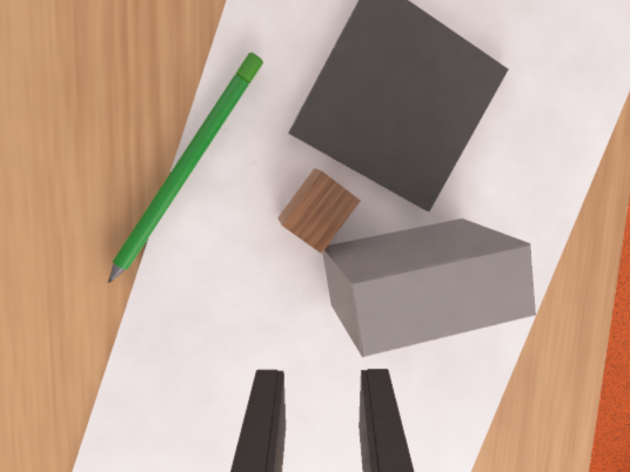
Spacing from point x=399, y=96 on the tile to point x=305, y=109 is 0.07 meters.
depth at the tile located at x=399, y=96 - 0.37 meters.
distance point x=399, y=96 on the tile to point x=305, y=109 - 0.07 meters.
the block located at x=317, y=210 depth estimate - 0.35 meters.
